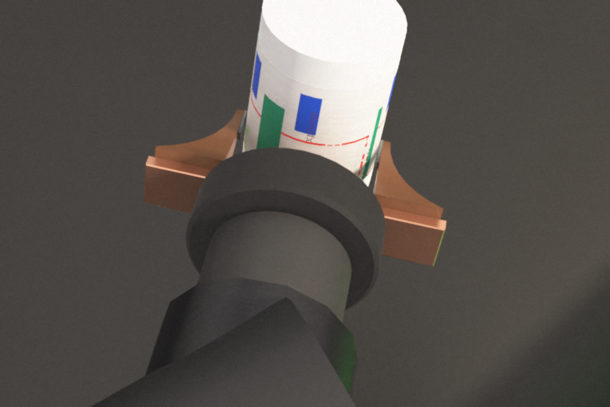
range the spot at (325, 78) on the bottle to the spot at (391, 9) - 0.049 m
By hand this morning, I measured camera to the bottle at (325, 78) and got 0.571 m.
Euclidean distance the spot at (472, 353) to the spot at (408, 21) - 0.268 m
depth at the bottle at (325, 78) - 0.571 m
